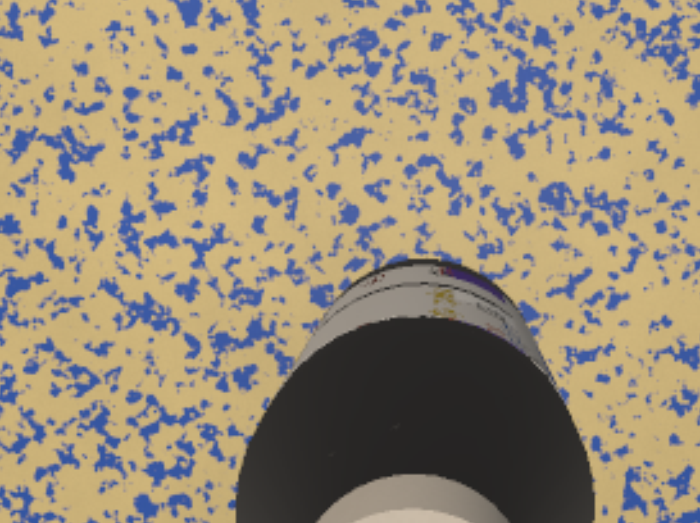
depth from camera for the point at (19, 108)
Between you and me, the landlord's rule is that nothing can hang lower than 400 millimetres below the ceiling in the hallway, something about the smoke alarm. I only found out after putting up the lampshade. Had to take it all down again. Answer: Depth: 272 millimetres.
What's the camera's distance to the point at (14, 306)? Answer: That's 278 millimetres.
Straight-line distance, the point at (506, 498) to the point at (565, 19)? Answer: Around 146 millimetres.
